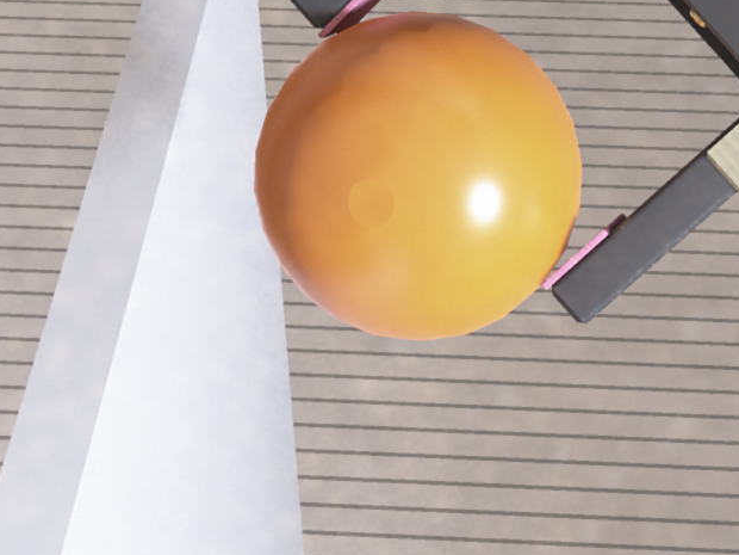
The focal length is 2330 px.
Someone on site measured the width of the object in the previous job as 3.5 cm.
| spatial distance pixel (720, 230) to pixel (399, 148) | 139.9 cm |
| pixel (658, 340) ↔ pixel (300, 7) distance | 127.7 cm |
